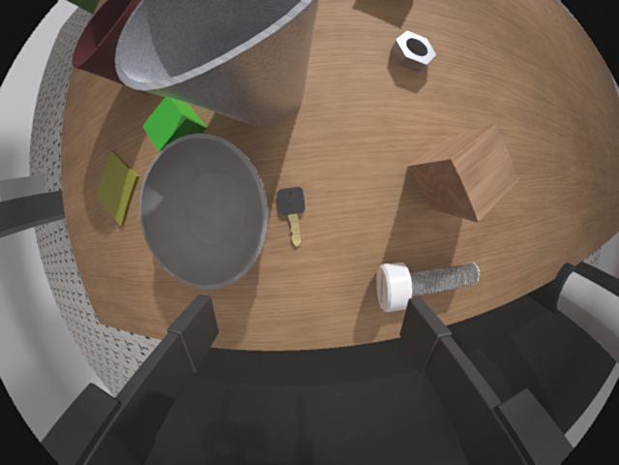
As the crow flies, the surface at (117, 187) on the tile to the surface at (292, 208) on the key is 0.199 m.
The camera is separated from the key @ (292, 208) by 0.161 m.
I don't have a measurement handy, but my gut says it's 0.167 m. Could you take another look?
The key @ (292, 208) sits 0.161 m from the camera.
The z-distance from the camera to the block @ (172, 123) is 0.12 m.
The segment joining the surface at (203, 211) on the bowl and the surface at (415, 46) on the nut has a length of 0.239 m.
